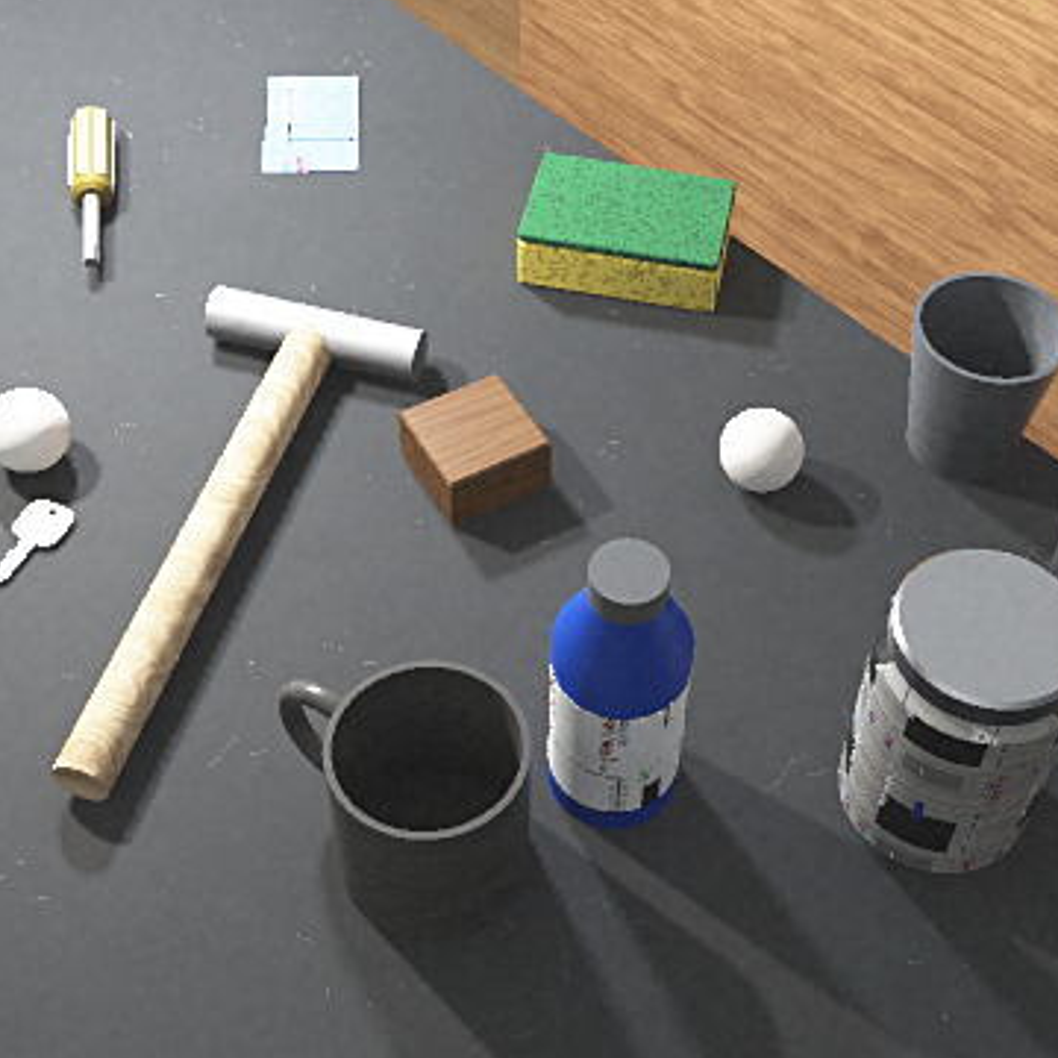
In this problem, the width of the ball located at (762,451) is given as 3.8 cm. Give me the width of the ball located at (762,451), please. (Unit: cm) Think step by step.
Real span ≈ 3.8 cm, as given
There's nothing to calculate: the width is 3.8 cm.
